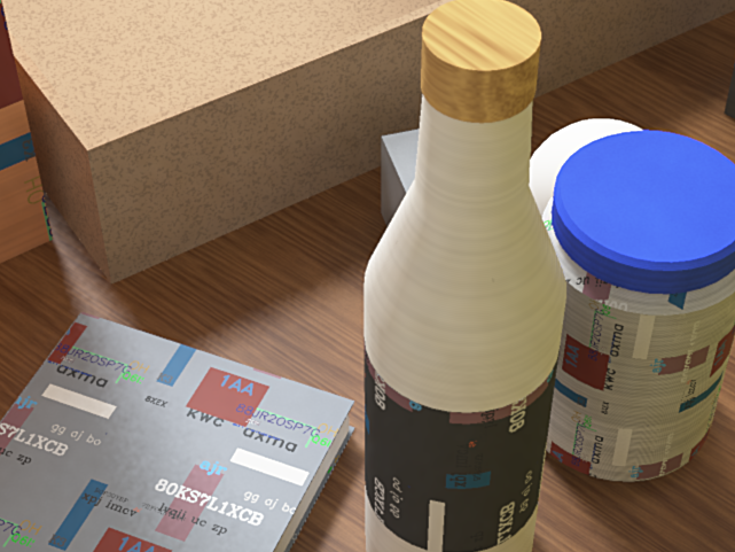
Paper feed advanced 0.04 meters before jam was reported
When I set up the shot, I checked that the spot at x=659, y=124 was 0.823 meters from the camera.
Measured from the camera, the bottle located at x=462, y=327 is 0.495 meters away.
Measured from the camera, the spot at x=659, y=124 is 0.823 meters away.
